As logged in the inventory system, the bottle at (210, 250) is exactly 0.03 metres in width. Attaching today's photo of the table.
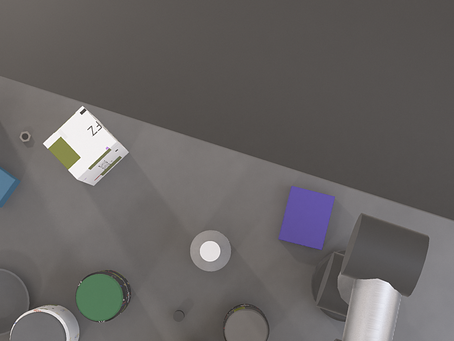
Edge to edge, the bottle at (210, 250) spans 0.03 metres.
